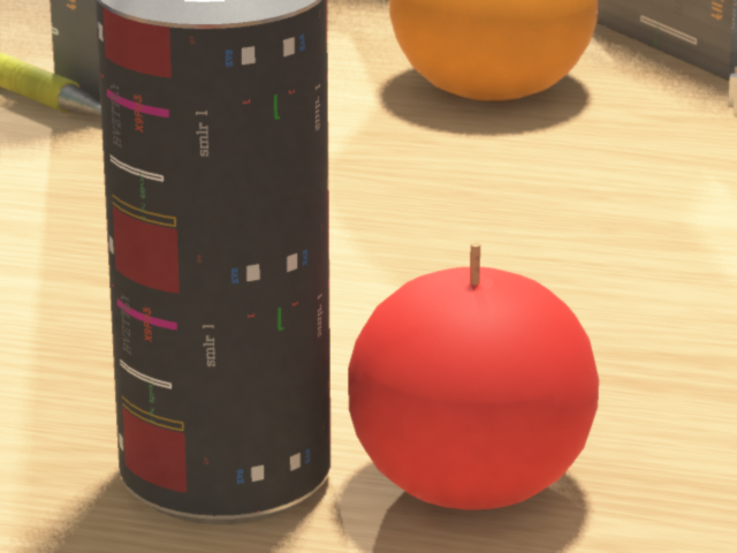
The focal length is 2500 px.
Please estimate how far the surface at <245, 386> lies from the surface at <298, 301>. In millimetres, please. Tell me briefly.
About 24 mm apart.
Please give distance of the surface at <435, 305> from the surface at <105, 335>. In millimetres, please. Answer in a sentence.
It comes to 140 mm.
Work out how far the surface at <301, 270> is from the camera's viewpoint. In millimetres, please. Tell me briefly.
Maybe 584 mm.
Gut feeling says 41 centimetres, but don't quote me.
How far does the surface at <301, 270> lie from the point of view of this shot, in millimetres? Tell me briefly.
Estimated at 584 mm.
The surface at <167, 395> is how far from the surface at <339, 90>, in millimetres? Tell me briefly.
Just about 297 mm.
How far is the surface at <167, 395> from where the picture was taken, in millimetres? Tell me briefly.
591 mm.
